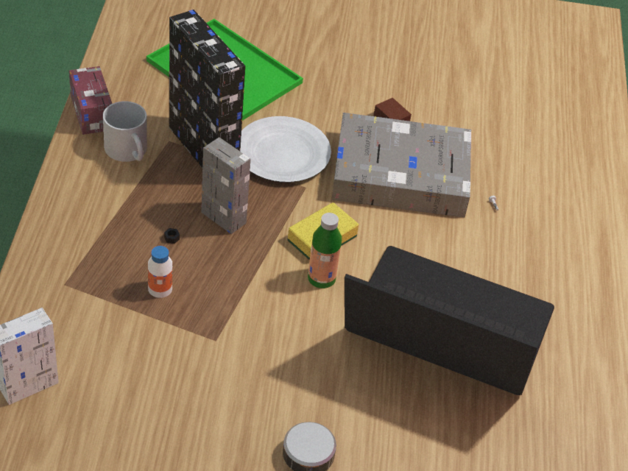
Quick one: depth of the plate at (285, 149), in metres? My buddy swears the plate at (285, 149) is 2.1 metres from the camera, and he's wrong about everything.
approximately 2.54 metres
